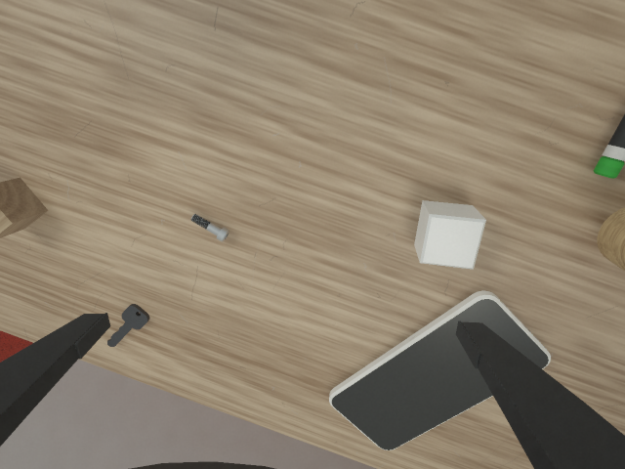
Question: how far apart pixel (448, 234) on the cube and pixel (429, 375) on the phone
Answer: 0.114 m

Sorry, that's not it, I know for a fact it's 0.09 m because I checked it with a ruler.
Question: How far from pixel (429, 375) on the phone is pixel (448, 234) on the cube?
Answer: 0.09 m

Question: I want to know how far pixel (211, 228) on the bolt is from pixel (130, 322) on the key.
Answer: 0.09 m

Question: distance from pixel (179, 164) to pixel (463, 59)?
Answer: 0.137 m

